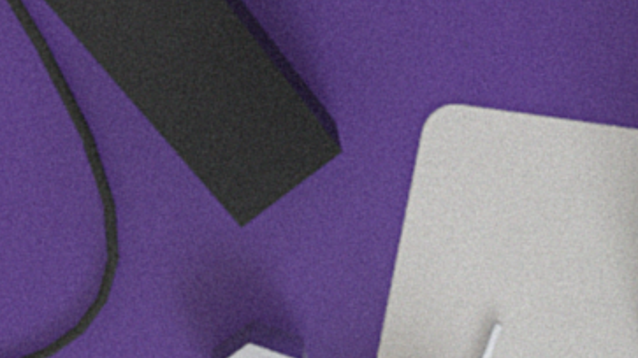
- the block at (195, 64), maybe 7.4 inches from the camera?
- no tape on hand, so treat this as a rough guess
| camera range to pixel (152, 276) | 8.8 inches |
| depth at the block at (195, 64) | 6.6 inches |
